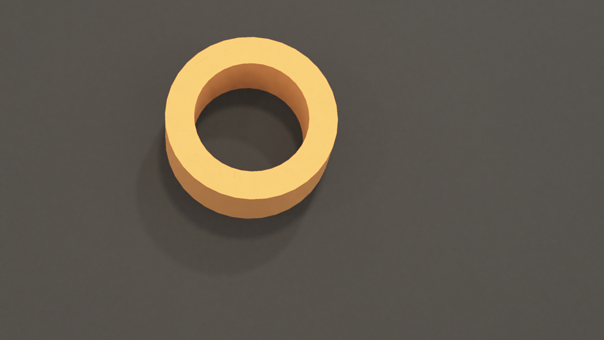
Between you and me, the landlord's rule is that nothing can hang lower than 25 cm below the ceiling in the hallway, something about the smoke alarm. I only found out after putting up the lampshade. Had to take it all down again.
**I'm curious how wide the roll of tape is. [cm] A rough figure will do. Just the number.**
5

